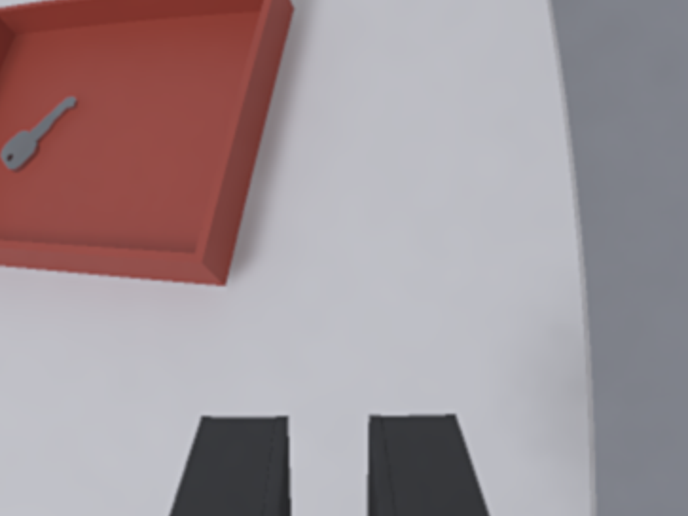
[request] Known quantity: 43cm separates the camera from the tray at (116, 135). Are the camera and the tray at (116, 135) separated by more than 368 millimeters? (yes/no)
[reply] yes
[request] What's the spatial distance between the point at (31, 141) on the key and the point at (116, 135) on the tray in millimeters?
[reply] 60
